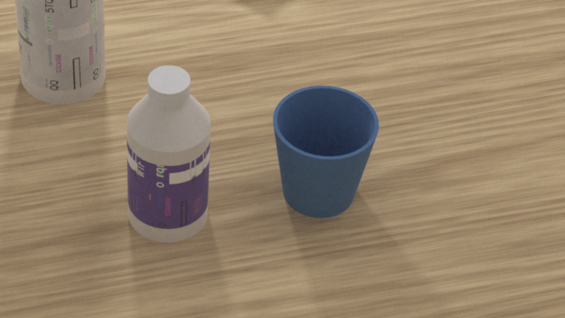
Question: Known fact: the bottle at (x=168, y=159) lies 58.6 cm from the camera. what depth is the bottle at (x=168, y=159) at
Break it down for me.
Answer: Distance = 58.6 cm (as stated)
There's nothing to calculate: the depth is 58.6 cm.
